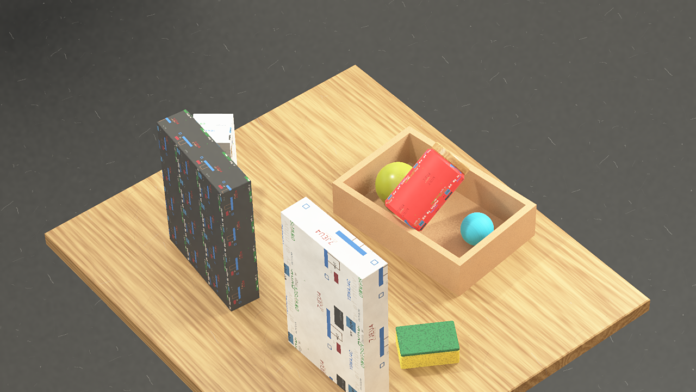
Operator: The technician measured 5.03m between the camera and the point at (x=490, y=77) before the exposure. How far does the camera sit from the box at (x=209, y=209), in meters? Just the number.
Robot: 3.49
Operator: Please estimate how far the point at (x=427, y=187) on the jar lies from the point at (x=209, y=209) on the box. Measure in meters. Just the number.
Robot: 0.39
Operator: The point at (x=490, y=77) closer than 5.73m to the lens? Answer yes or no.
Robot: yes
